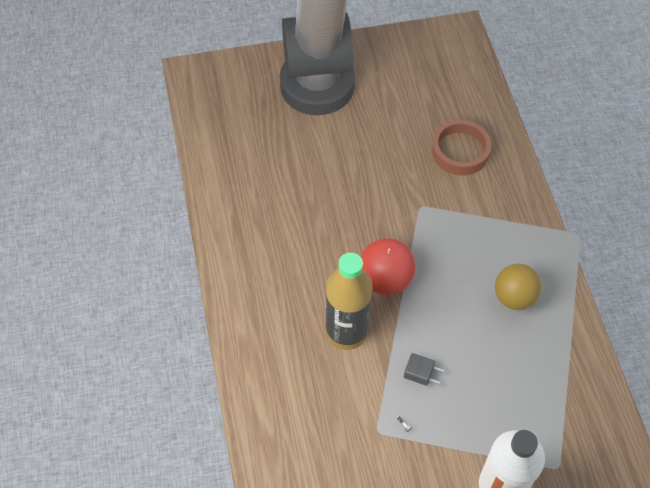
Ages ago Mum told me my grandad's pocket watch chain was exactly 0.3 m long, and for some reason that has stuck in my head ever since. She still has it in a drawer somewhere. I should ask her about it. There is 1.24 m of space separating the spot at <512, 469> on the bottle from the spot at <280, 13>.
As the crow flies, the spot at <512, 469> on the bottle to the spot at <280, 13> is 1.24 m.
